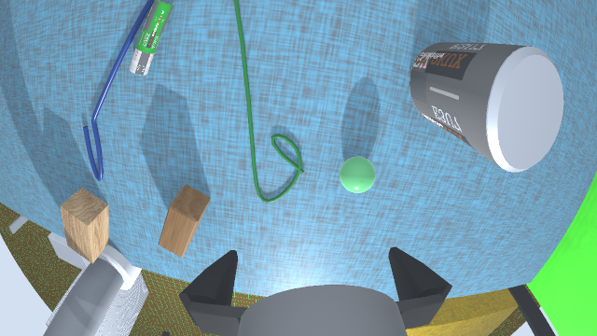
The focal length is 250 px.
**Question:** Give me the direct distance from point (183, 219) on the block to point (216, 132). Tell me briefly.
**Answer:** I get 8.4 centimetres.

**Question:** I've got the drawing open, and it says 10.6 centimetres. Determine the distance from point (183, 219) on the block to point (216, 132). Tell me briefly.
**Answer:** 10.6 centimetres

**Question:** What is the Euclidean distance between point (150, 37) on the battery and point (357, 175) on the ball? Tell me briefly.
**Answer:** It comes to 25.8 centimetres.

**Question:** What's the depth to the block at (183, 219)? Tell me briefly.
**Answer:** It's 25.4 centimetres away.

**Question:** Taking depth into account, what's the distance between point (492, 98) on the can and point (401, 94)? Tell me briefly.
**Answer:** I get 13.6 centimetres.

